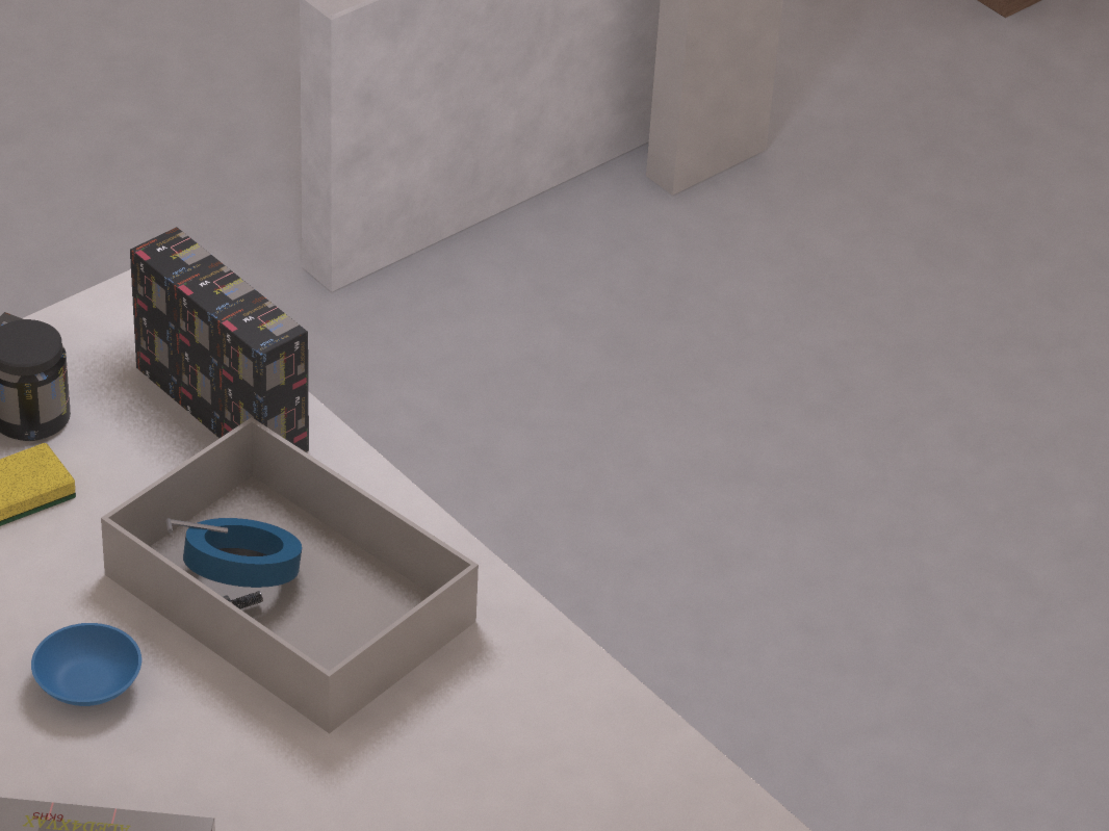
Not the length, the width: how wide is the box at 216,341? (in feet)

Probably around 0.8 feet.

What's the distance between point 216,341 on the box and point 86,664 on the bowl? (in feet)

Around 1.2 feet.

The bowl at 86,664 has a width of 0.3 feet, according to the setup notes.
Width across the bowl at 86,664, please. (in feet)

0.3 feet wide.

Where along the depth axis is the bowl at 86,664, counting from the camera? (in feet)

The camera is 8.7 feet from the bowl at 86,664.

